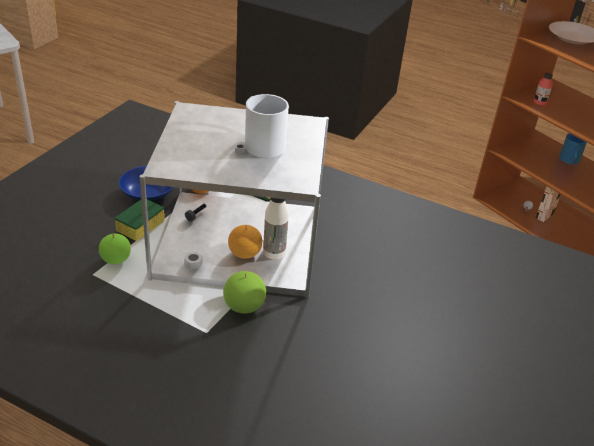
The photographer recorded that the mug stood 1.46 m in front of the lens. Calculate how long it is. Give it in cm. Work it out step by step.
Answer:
Depth ~ 146.0 cm, as given
Edges: (264, 157), (267, 95)
Size in pixels = sqrt((267 - 264)**2 + (157 - 95)**2) = 62 px
Focal length ~ 710 px
True size = depth * size in pixels / focal length = 146.0 * 62 / 710 = 12.7 cm
